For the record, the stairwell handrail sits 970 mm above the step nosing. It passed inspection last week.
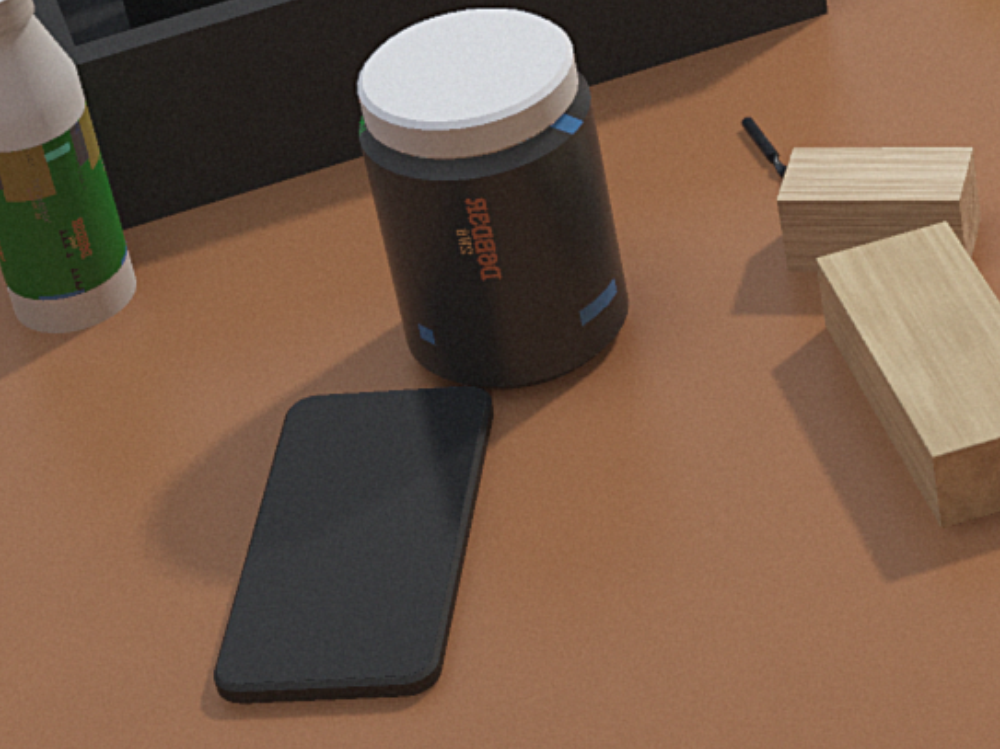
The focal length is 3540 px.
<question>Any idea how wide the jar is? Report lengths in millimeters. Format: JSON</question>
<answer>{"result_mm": 78}</answer>
